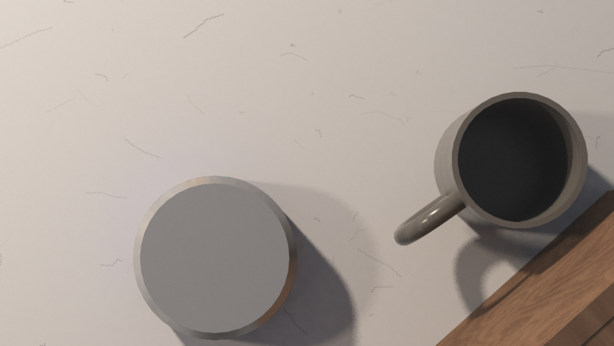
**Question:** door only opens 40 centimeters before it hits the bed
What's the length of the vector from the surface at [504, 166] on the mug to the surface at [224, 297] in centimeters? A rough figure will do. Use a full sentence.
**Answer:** Measured point to point, the surface at [504, 166] on the mug and the surface at [224, 297] are 17 centimeters apart.

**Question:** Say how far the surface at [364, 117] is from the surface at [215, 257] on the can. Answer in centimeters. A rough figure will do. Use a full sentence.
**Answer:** Going straight from the surface at [215, 257] on the can to the surface at [364, 117] covers 11 centimeters.

